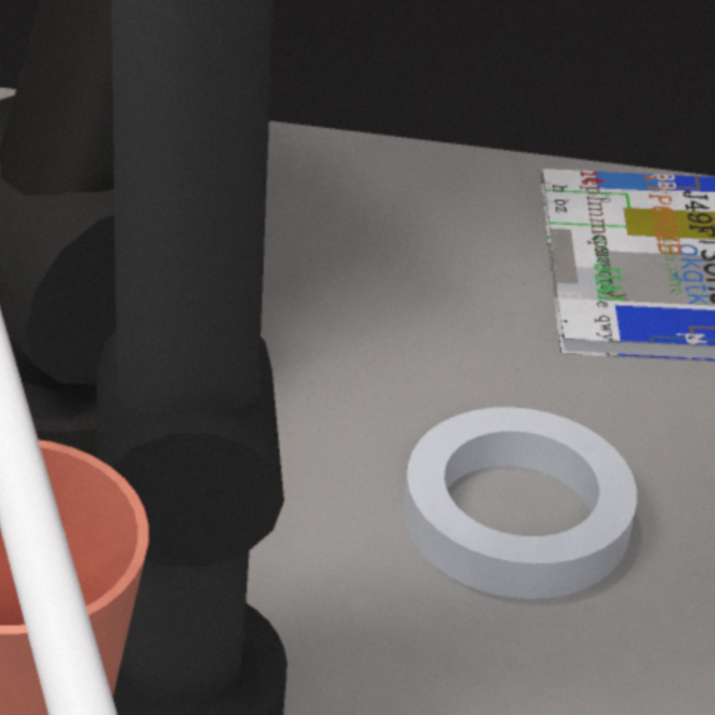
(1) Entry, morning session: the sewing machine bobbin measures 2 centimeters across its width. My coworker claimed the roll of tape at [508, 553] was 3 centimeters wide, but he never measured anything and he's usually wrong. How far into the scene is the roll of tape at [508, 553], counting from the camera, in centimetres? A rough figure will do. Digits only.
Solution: 110
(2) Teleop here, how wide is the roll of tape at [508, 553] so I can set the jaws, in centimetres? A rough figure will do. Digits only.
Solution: 11
